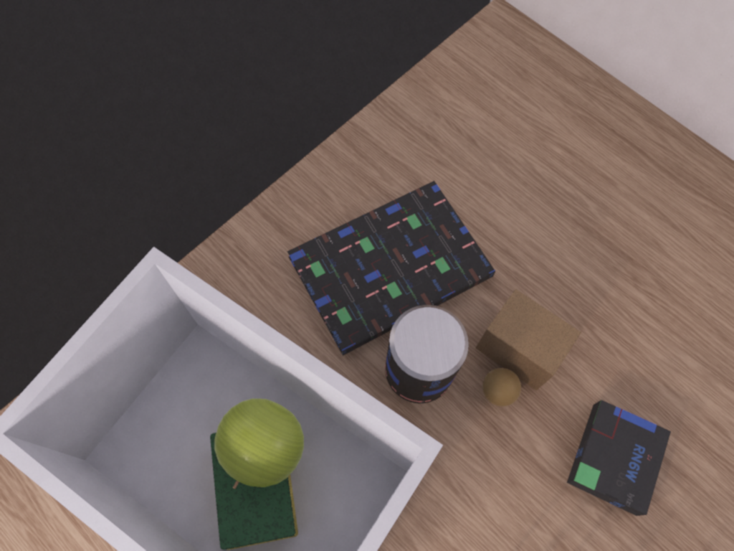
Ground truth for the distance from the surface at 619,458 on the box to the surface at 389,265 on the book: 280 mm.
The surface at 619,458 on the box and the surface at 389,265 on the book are 280 mm apart.
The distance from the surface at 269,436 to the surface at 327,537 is 137 mm.
